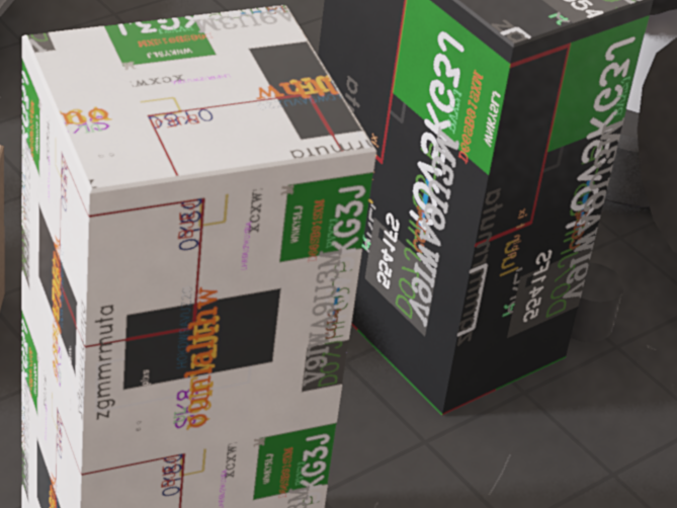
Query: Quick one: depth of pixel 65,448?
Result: 52 cm
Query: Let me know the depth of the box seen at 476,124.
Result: 60.8 cm
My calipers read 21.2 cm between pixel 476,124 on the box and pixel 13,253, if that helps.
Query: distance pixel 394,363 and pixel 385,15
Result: 13.9 cm
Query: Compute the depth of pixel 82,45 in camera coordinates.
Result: 48.7 cm
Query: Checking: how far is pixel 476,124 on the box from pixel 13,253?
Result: 21.2 cm
